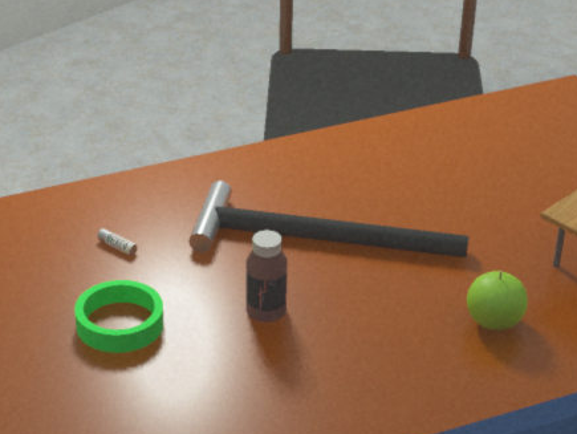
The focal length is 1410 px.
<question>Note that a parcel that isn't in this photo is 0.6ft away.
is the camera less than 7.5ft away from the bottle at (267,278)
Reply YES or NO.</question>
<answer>YES</answer>
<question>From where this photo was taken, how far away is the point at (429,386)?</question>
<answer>Roughly 4.7ft.</answer>
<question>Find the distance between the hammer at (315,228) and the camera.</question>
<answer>Estimated at 5.3ft.</answer>
